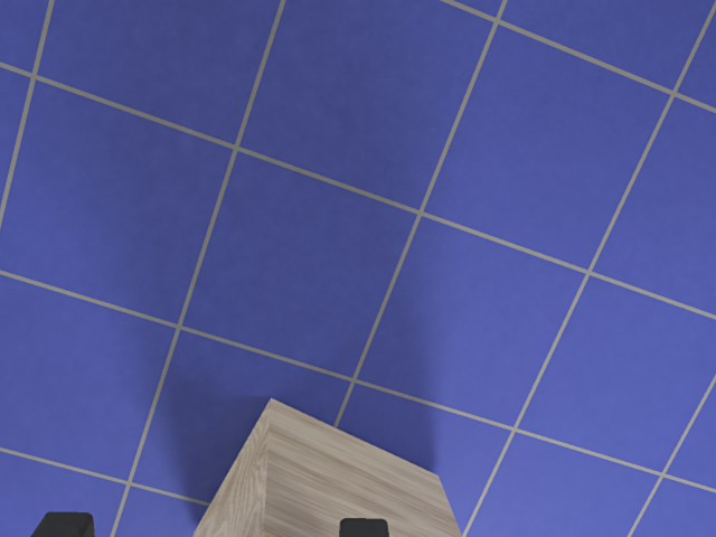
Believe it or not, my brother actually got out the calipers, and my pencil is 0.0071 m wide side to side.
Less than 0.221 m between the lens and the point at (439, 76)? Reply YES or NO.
YES

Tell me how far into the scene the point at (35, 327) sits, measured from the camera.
0.182 m

